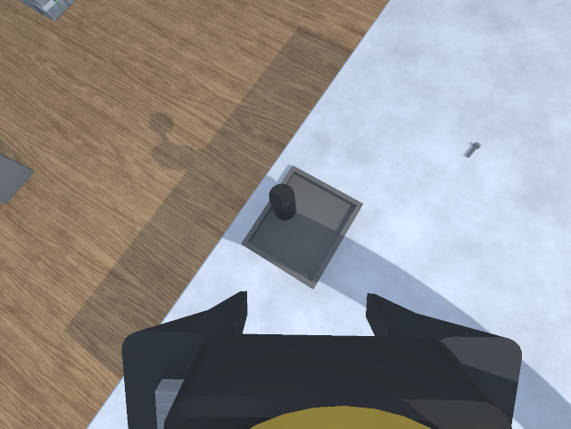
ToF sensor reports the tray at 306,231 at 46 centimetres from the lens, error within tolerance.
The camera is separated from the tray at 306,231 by 46 centimetres.
